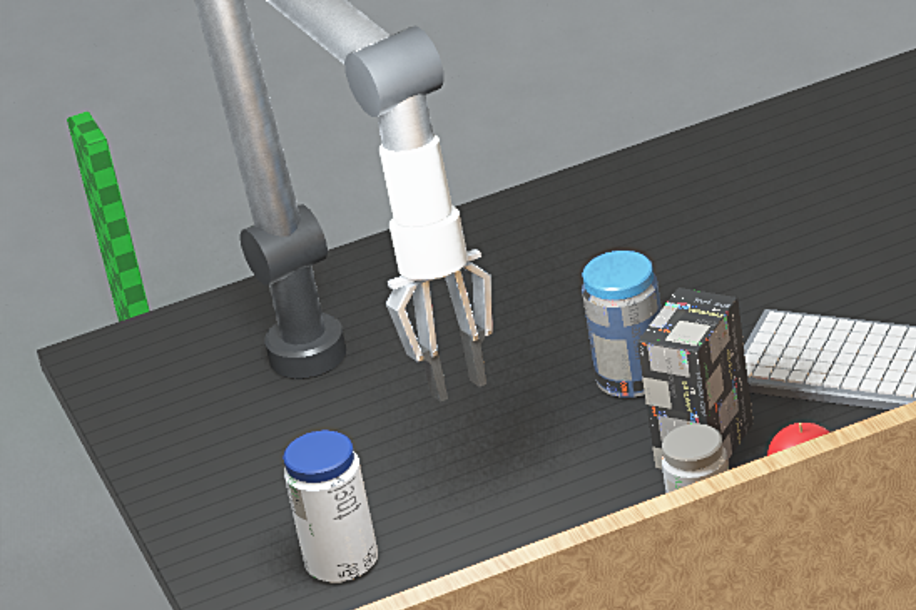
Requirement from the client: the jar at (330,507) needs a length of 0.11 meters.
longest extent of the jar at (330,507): 0.15 meters
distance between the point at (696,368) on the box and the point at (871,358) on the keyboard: 0.26 meters
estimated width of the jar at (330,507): 0.07 meters
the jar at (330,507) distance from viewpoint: 3.17 meters
